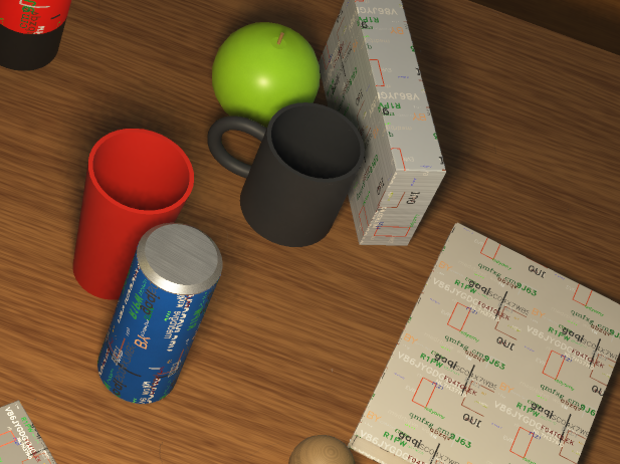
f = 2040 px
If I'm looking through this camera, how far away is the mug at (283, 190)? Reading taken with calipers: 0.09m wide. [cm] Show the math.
Real size ≈ 9.0 cm (your figure)
Endpoints: (240, 194), (359, 133)
Apparent size = √((359 - 240)² + (194 - 133)²) = 134 px
Distance = focal length × real size / apparent size = 2040 × 9.0 / 134 = 137.0 cm
